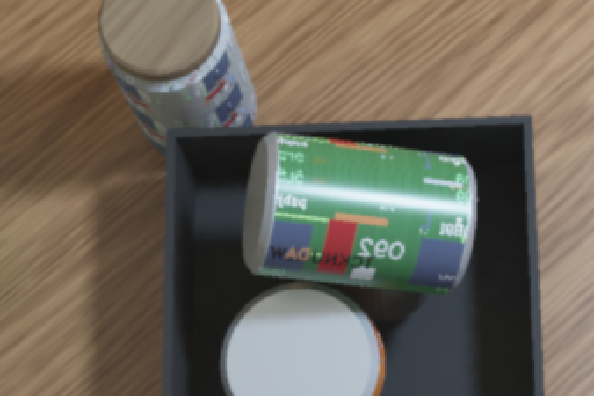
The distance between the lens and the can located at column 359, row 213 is 1.081 m.
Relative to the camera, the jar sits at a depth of 1.101 m.
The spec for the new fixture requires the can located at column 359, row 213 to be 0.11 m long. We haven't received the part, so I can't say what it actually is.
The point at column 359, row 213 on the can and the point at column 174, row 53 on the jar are 0.129 m apart.
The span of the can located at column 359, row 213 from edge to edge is 0.072 m.
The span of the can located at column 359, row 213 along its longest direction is 0.12 m.
